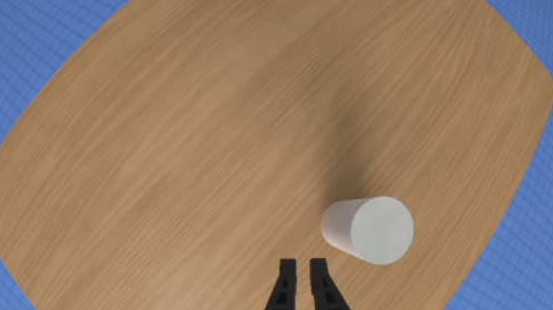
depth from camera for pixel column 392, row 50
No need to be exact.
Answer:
9 inches.
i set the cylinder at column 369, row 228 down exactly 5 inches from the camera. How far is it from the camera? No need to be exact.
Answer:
5 inches.
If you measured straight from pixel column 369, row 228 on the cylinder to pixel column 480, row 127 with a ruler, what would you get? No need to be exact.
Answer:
6 inches.
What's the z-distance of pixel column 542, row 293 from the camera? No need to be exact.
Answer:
7 inches.
